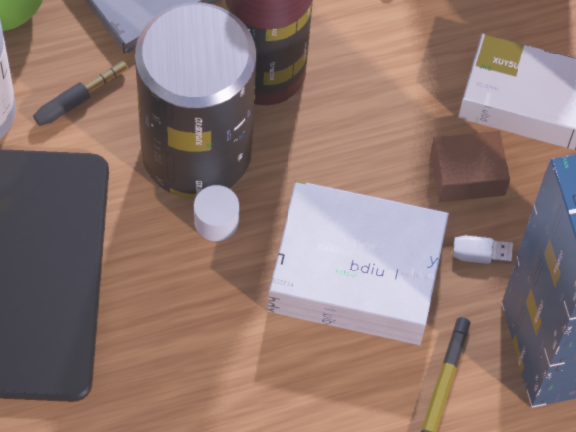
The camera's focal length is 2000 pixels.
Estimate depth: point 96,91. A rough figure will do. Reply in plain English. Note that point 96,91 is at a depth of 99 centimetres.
It's 99 centimetres.

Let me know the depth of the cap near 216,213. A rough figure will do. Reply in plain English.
The camera is 94 centimetres from the cap near 216,213.

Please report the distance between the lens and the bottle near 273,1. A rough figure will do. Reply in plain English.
That's 91 centimetres.

